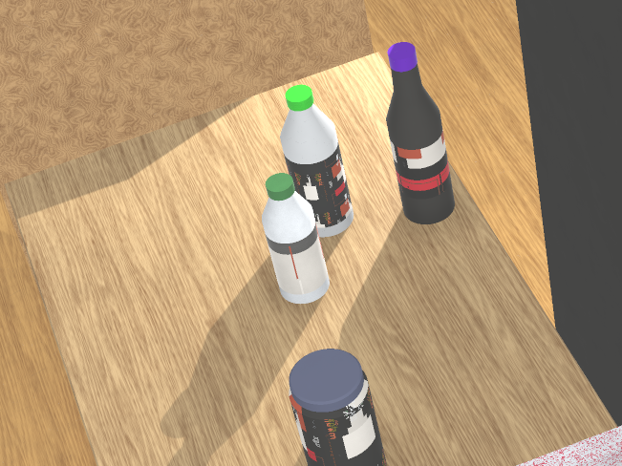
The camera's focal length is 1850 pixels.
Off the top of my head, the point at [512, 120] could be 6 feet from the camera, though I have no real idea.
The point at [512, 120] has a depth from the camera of 12 feet.
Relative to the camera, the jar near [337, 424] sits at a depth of 5.8 feet.
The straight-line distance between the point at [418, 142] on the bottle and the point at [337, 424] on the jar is 1.3 feet.
